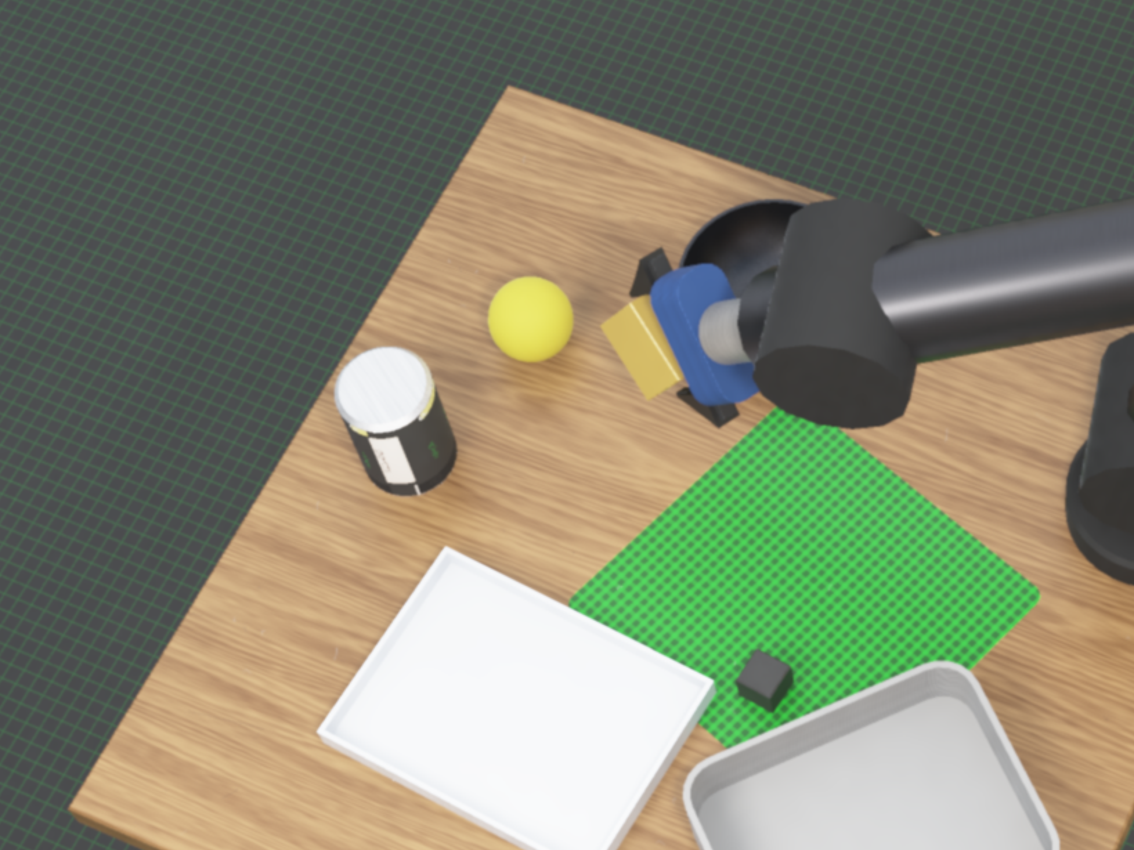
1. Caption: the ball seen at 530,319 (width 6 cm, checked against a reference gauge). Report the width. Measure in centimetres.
6 cm wide.
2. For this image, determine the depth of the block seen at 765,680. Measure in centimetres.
That's 186 cm.
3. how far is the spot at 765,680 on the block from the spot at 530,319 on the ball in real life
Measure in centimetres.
Straight line: 32 cm.
